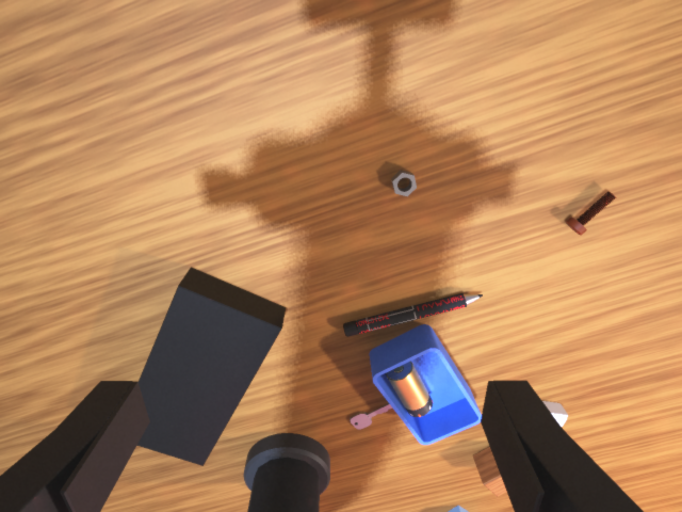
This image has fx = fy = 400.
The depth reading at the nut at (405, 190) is 29cm.
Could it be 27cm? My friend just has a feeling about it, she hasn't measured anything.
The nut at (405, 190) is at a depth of 29cm.
